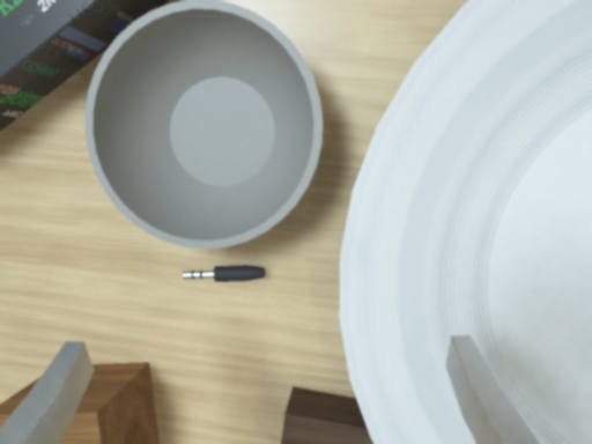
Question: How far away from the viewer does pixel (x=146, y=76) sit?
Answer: It's roughly 185 mm from the lens.

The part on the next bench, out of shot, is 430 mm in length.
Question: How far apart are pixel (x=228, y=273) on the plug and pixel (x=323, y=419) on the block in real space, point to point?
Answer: Around 67 mm.

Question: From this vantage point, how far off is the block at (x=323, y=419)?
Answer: Close to 186 mm.

